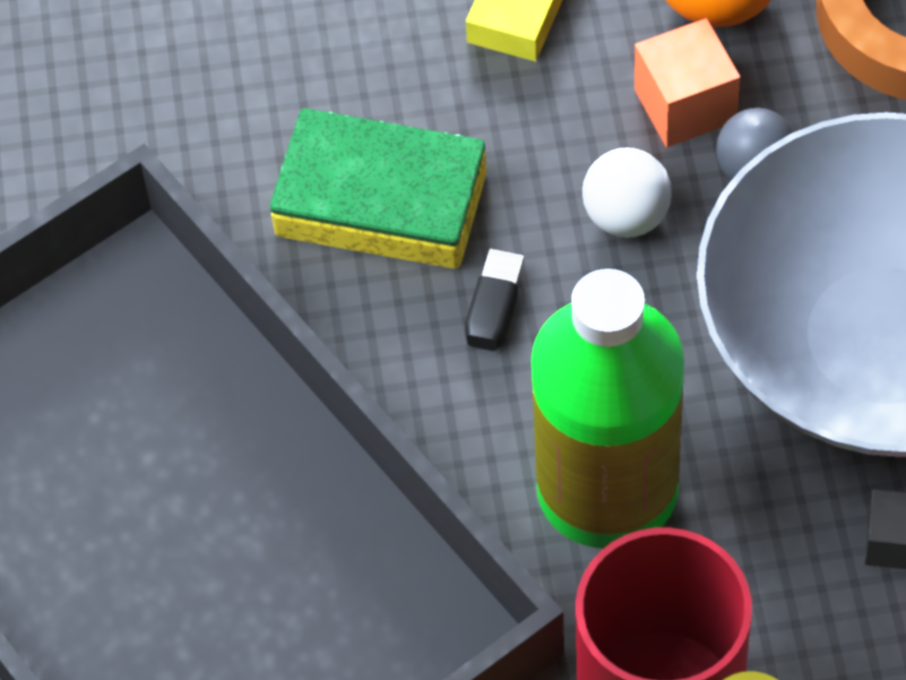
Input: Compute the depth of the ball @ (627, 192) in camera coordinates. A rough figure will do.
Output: About 1.5 m
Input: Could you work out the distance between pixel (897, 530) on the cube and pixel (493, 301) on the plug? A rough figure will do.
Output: About 0.2 m
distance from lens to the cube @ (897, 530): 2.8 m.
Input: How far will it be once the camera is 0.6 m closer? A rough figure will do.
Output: 2.2 m
